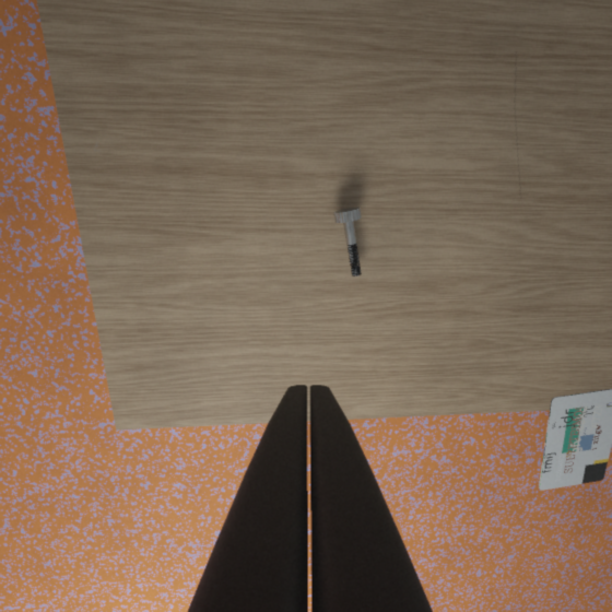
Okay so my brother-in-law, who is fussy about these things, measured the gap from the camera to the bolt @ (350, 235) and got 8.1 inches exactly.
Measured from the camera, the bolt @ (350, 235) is 8.1 inches away.
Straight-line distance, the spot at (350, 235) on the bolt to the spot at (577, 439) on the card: 9.5 inches.
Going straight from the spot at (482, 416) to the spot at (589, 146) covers 7.2 inches.
